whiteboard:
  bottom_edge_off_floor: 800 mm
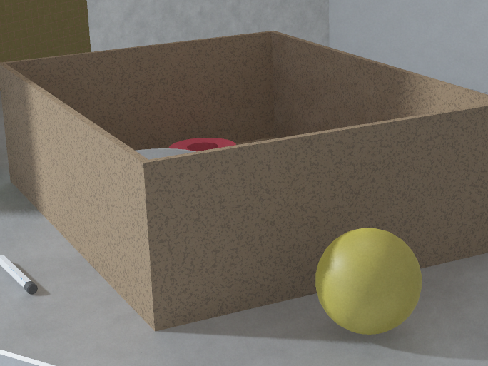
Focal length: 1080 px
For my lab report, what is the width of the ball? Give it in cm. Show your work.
Depth ≈ 70.3 cm
Opposite edges: (331, 243), (406, 318)
Size in pixels = √((406 − 331)² + (318 − 243)²) = 106 px
Physical size = depth × size in pixels ÷ focal length = 70.3 × 106 ÷ 1080 = 6.9 cm
